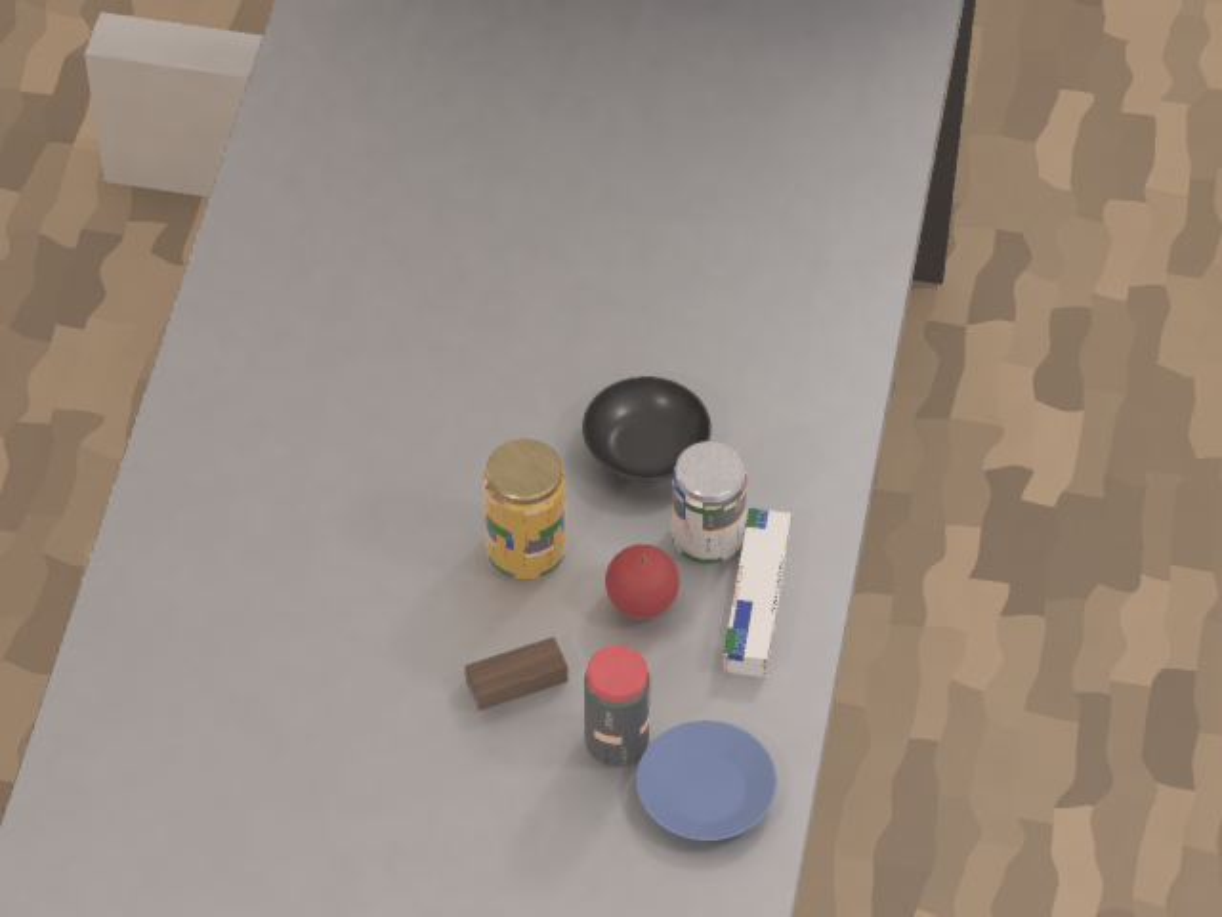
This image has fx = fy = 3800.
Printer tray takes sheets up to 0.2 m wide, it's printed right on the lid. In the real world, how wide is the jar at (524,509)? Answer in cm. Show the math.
Distance: about 413.8 cm
Opposite edges: (486, 510), (564, 507)
Size in the image = sqrt((564 - 486)^2 + (510 - 507)^2) = 78 px
Physical size = distance * size in the image / focal length = 413.8 * 78 / 3800 = 8.5 cm
